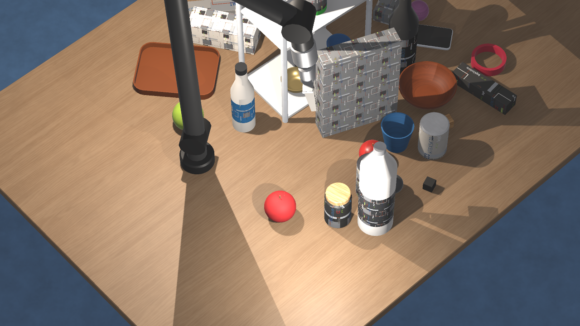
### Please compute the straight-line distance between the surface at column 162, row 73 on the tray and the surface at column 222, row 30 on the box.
about 0.2 meters

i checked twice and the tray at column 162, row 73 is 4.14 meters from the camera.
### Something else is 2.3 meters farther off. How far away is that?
6.44 meters

